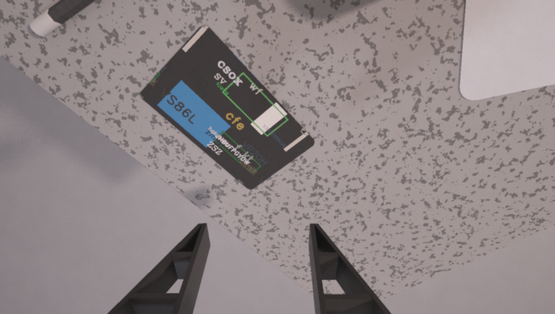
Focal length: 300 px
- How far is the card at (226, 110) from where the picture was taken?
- approximately 6.5 in
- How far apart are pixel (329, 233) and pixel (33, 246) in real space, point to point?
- approximately 58.9 in
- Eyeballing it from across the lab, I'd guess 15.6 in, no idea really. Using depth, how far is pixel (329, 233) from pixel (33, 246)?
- approximately 58.9 in
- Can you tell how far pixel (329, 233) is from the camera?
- approximately 8.4 in
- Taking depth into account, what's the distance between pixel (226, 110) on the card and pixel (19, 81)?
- approximately 40.3 in
